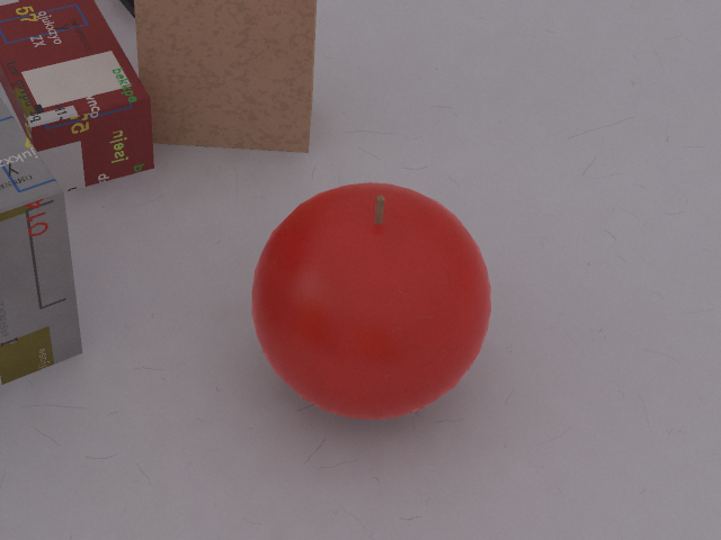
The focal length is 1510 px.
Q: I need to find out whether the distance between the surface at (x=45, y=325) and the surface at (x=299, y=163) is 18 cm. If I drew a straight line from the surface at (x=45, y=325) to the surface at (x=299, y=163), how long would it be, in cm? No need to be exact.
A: About 14 cm.
